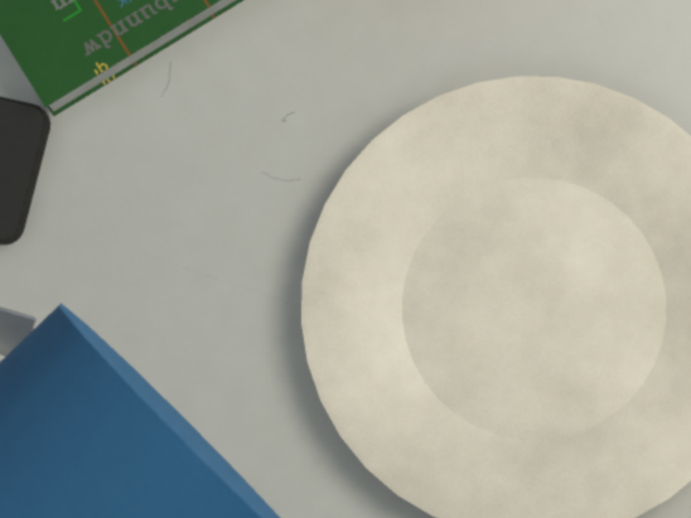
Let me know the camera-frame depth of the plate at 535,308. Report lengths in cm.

about 99.7 centimeters

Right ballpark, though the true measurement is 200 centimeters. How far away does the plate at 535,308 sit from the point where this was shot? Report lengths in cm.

200 centimeters

